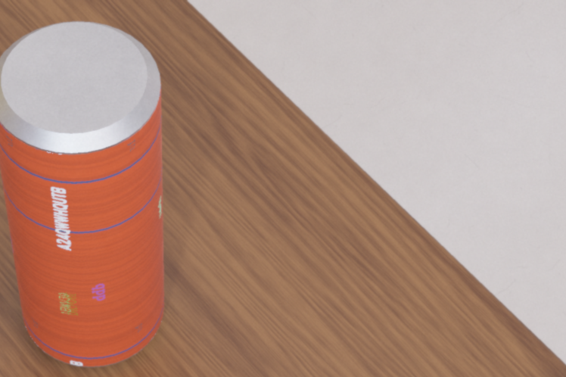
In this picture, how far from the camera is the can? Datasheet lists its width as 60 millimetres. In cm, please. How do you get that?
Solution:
Physical span = 6.0 cm (given)
Endpoints: (4, 196), (162, 192)
Span in the image = sqrt((162 - 4)**2 + (196 - 192)**2) = 158 px
Focal length ~ 1610 px
Depth = focal length * physical span / span in the image = 1610 * 6.0 / 158 = 61.1 cm
